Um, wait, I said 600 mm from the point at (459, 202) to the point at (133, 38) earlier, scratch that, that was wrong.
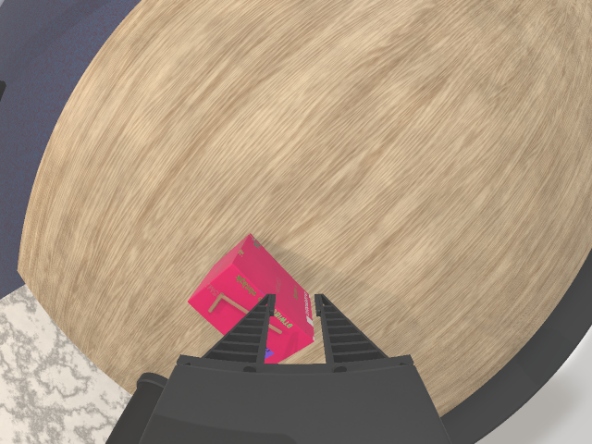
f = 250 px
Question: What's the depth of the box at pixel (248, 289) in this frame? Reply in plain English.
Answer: The box at pixel (248, 289) sits 180 mm from the camera.

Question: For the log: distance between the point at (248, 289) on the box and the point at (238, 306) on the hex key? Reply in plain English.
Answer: The distance from the point at (248, 289) on the box to the point at (238, 306) on the hex key is 17 mm.

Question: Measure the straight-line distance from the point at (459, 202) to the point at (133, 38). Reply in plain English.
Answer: Between the point at (459, 202) and the point at (133, 38), the distance is 438 mm.

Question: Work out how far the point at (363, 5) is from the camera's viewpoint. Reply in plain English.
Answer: Seen from the camera, the point at (363, 5) lies at a depth of 193 mm.

